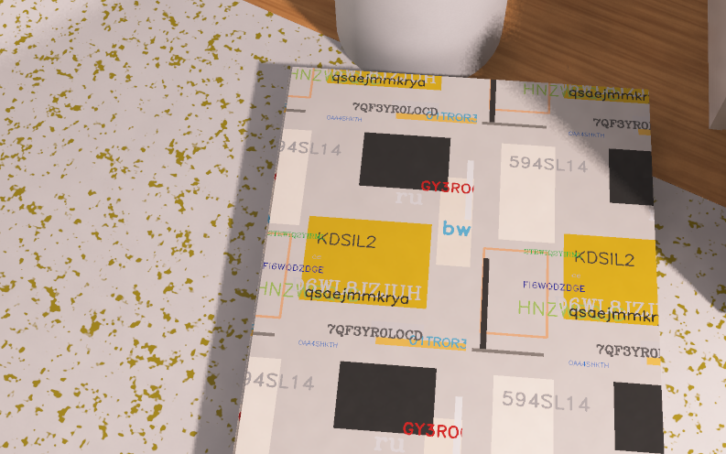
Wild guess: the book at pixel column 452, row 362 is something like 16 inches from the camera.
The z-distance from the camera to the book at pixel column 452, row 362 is 14.5 inches.
